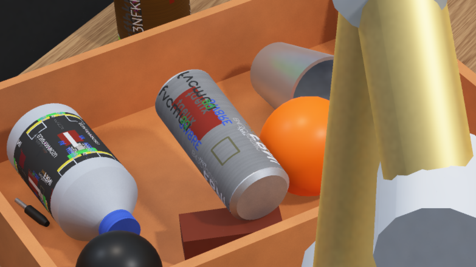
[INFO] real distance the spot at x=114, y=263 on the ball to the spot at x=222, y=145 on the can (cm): 14
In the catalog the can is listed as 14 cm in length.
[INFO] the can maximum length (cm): 14
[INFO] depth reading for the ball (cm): 128
